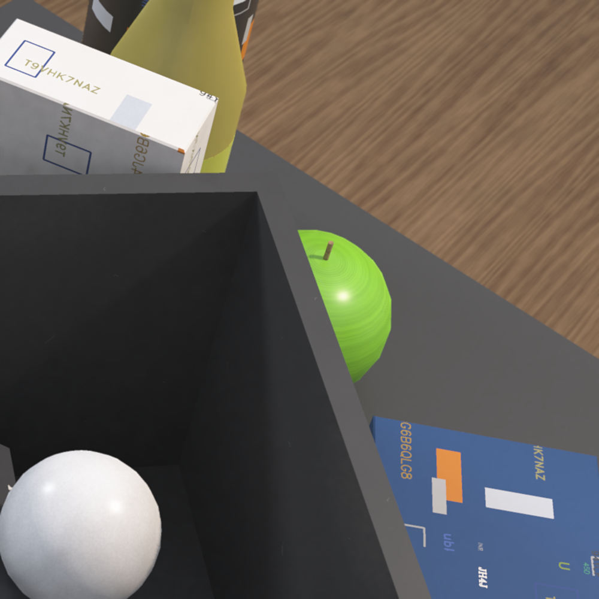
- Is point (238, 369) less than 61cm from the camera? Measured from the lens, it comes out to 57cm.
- yes
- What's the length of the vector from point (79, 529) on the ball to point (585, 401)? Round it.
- Straight line: 30cm.
